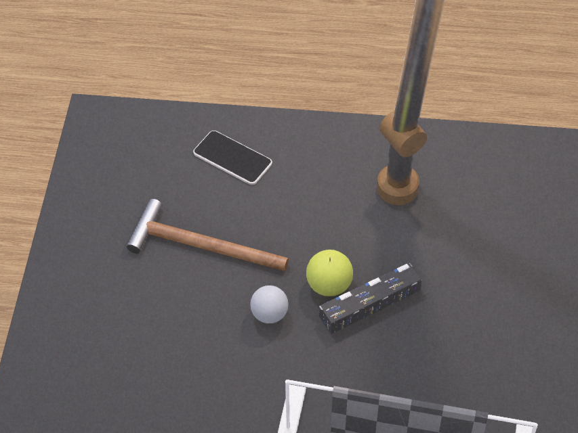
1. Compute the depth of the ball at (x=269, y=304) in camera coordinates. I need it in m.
roughly 2.2 m
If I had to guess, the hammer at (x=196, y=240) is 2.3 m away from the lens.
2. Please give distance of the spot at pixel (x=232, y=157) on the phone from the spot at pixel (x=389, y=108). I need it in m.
roughly 1.1 m
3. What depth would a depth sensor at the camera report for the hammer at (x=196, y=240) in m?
roughly 2.33 m
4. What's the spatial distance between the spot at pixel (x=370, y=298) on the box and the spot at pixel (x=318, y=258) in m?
roughly 0.11 m
